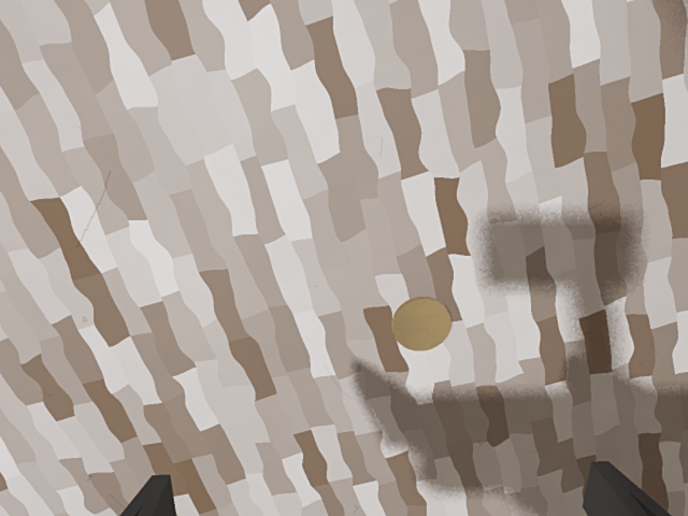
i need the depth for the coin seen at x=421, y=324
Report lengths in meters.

0.194

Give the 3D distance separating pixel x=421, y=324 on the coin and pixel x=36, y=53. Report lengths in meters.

0.169

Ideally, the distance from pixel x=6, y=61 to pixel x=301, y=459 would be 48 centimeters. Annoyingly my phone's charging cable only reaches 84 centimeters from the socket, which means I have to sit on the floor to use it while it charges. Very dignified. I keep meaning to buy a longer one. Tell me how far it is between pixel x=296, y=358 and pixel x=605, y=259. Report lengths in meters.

0.132

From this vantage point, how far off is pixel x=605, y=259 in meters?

0.189

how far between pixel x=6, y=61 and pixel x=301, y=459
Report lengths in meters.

0.194

